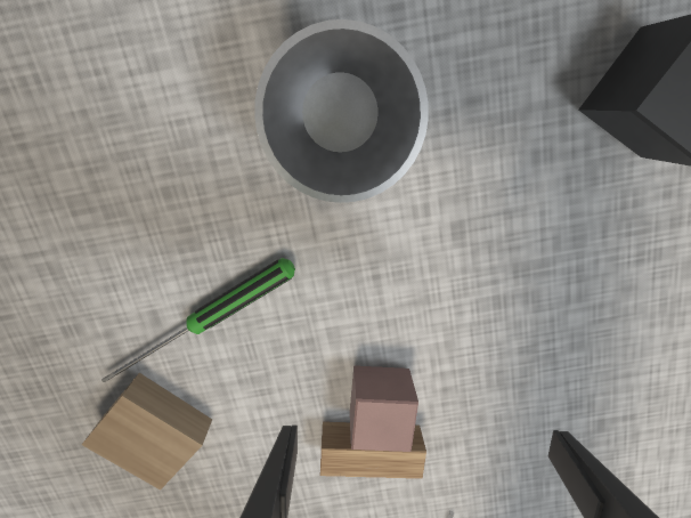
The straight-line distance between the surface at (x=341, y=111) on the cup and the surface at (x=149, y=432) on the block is 22.7 cm.
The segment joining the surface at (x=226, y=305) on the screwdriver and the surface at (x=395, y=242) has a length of 10.7 cm.
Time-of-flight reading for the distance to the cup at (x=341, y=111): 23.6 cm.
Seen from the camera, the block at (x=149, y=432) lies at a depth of 27.7 cm.
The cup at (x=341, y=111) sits 23.6 cm from the camera.
